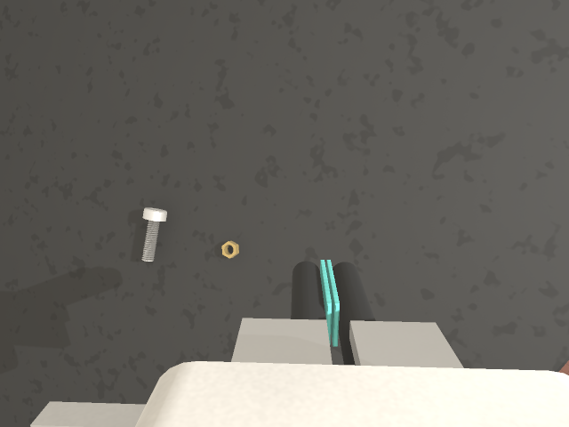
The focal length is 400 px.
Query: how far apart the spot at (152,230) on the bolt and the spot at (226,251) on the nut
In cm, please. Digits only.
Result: 5.3
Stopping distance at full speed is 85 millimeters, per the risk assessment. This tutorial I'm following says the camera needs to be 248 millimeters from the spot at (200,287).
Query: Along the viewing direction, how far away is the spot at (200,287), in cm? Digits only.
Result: 27.3
